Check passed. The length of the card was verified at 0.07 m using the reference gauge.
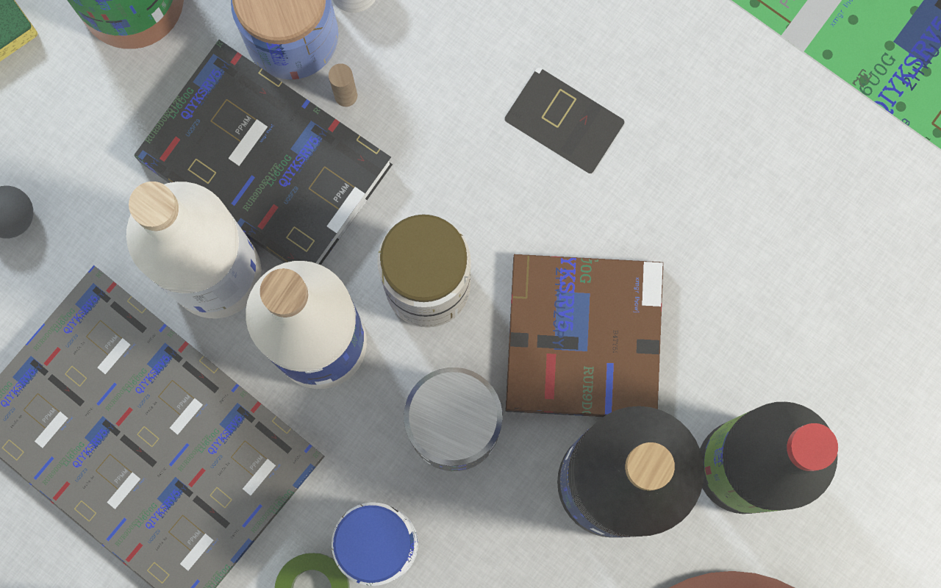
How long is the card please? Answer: 0.07 m
